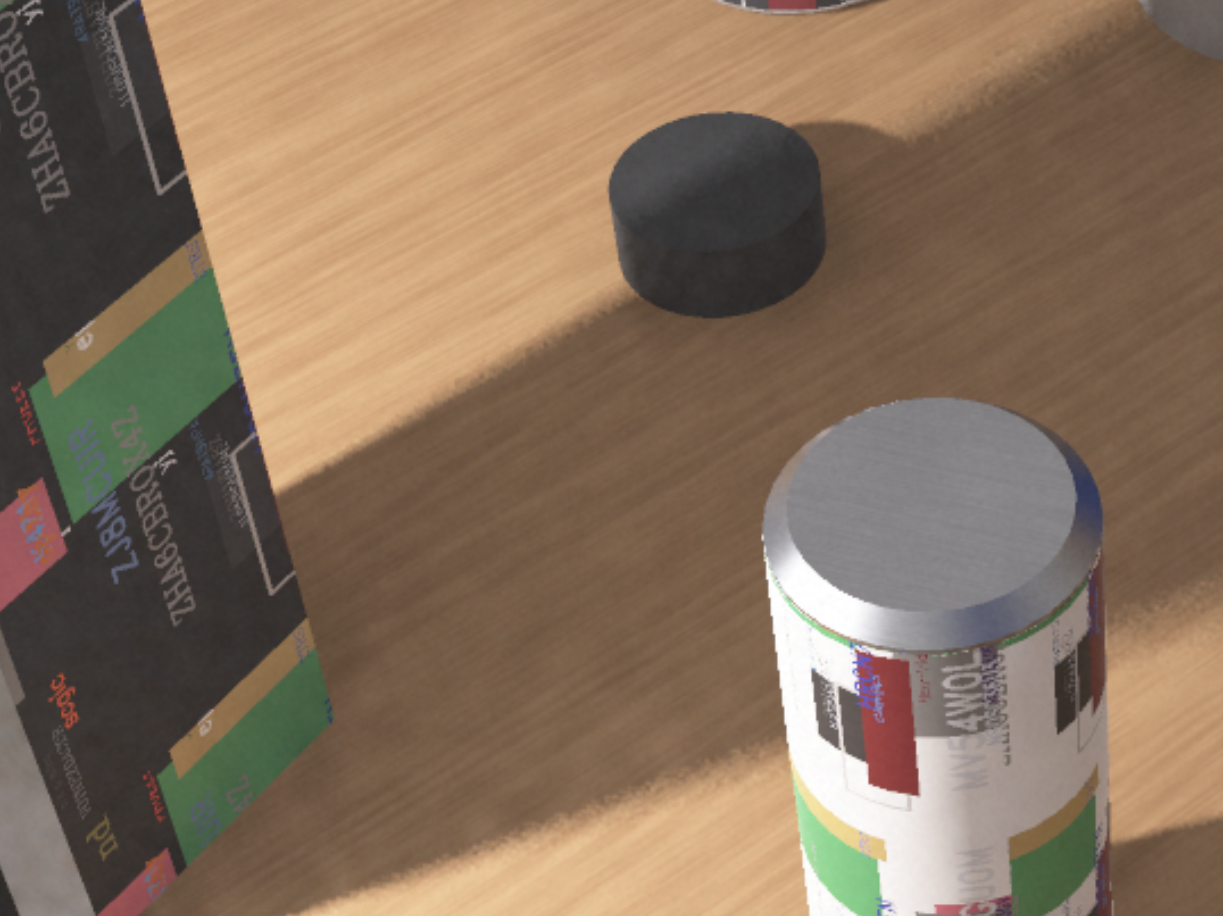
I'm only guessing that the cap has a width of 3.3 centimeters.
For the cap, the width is 4.8 centimeters.
